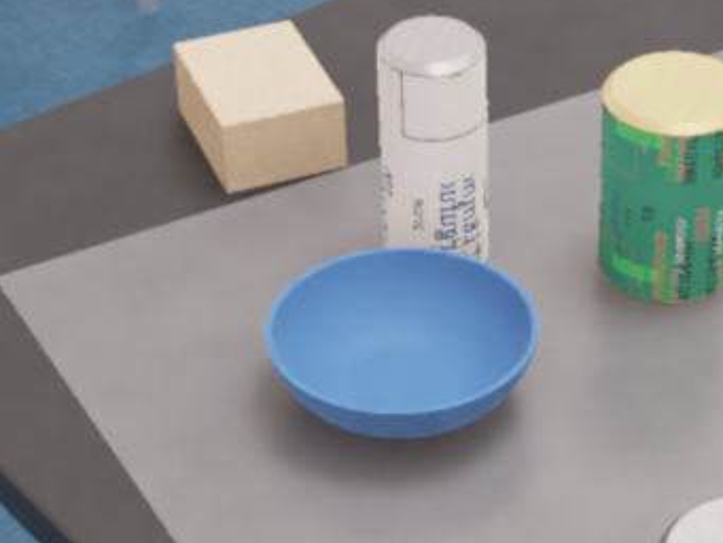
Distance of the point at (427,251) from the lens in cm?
119.5
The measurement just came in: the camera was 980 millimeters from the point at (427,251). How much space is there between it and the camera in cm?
98
